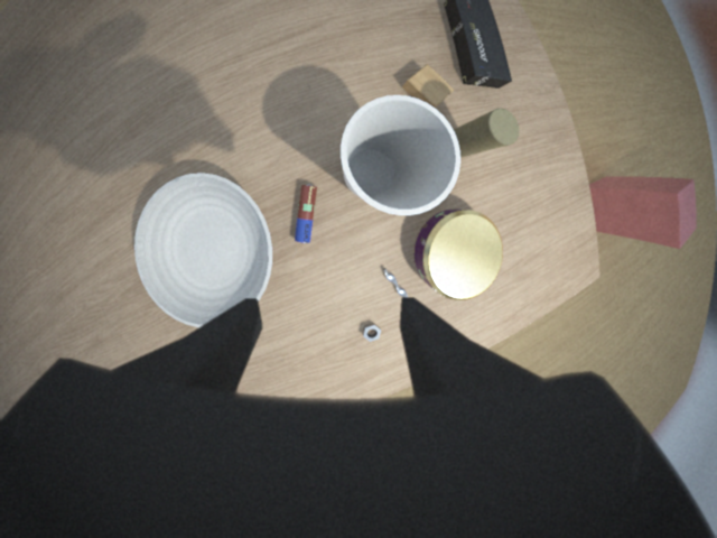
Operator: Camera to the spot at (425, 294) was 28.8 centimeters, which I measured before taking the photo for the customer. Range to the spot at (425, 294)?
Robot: 28.8 centimeters
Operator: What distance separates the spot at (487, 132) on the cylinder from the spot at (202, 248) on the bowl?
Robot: 26.1 centimeters
